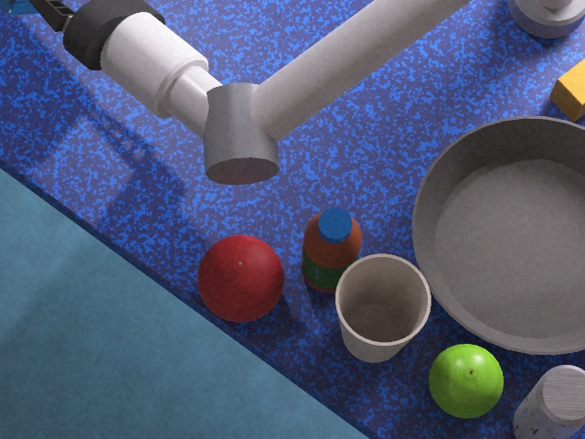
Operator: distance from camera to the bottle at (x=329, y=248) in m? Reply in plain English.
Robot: The camera is 1.33 meters from the bottle at (x=329, y=248).
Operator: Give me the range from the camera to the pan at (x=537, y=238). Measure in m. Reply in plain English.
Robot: Maybe 1.45 meters.
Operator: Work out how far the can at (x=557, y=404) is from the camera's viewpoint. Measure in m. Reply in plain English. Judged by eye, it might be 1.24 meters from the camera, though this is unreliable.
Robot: The depth is 1.26 meters.
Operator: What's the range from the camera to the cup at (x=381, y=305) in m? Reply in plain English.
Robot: It's about 1.42 meters away.
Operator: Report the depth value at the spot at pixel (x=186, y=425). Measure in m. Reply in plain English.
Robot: I'd estimate 2.02 meters.
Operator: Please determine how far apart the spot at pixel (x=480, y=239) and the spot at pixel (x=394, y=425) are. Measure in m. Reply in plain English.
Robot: roughly 0.2 meters
